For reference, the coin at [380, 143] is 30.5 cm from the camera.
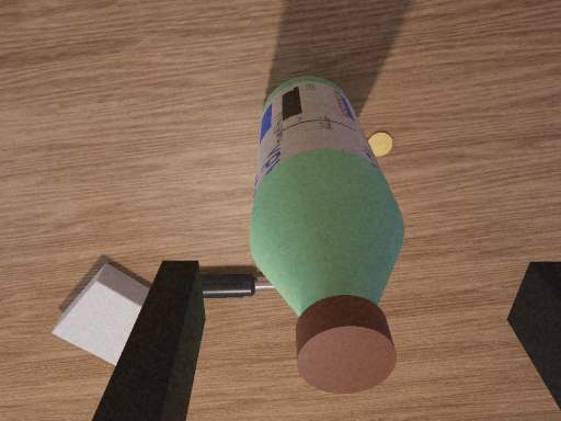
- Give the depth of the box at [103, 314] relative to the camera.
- 35.8 cm
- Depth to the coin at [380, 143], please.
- 30.5 cm
